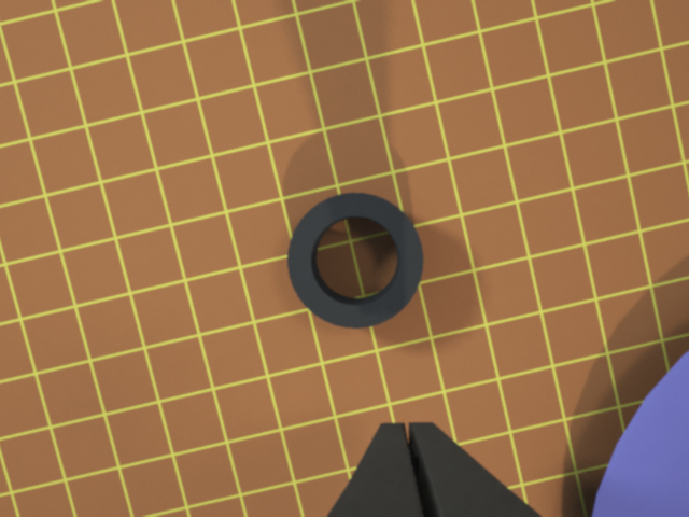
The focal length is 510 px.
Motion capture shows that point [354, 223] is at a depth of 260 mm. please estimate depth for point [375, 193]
roughly 259 mm
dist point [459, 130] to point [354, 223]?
roughly 71 mm
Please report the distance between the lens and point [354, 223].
260 mm
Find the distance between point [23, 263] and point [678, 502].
roughly 355 mm
